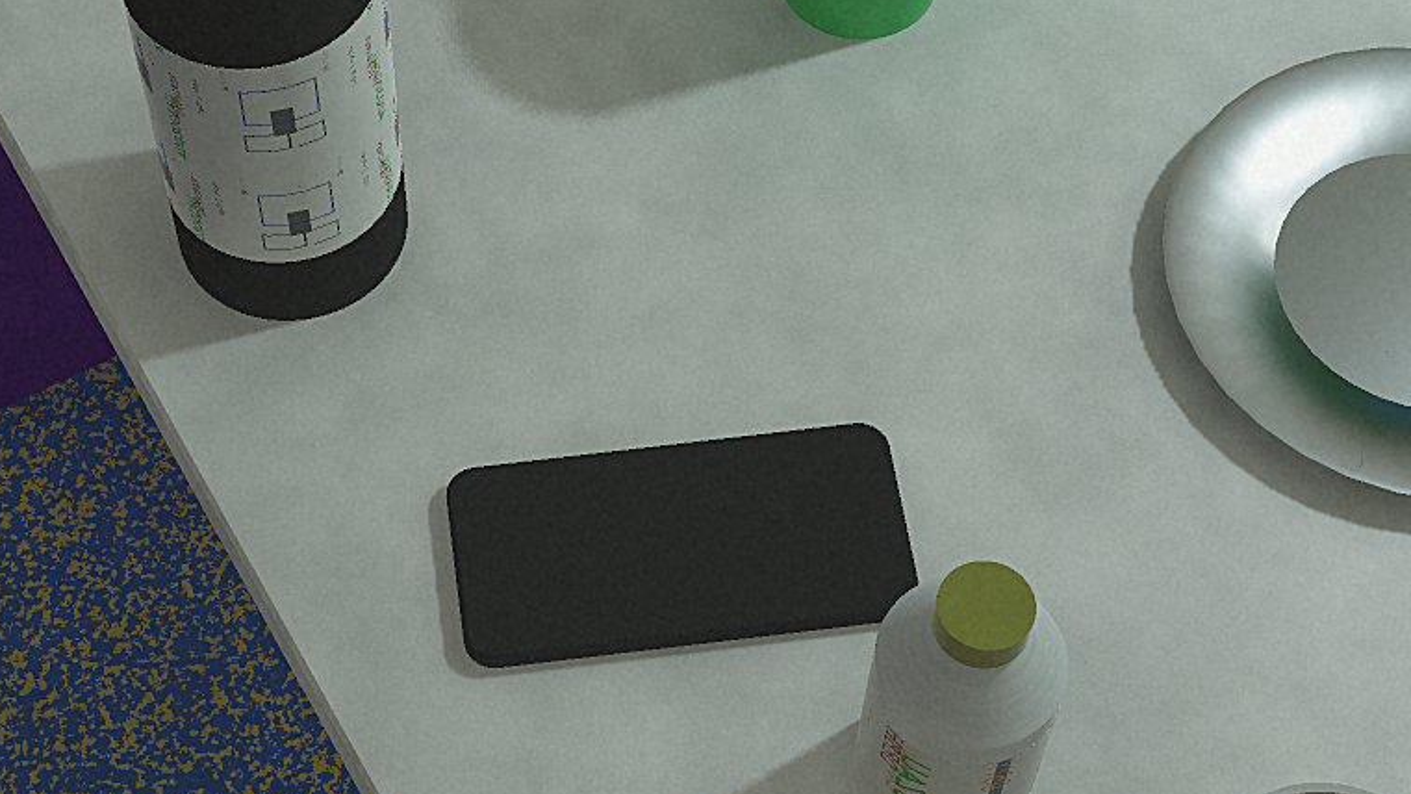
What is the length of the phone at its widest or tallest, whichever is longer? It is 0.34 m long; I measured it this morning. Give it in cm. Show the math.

True span = 34.0 cm (given)
No estimate is needed, so the answer is 34.0 cm.
